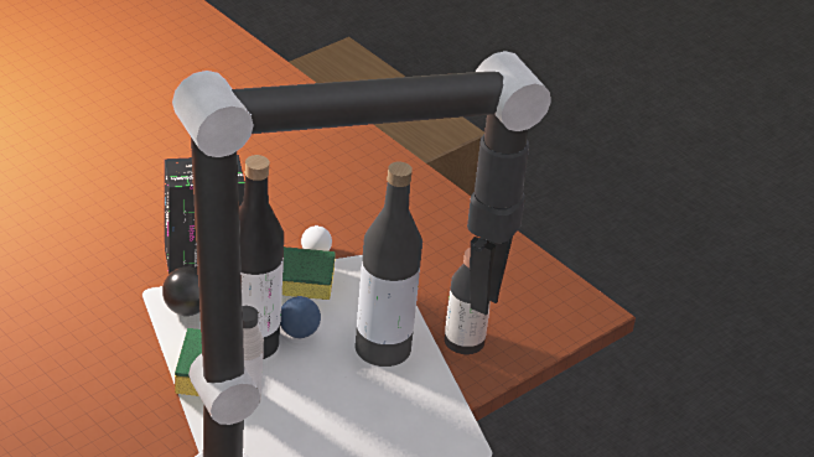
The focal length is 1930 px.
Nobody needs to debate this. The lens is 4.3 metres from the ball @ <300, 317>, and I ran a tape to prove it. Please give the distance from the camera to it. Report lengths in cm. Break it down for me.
Depth = 430.0 cm, as given
So the depth is 430.0 cm.
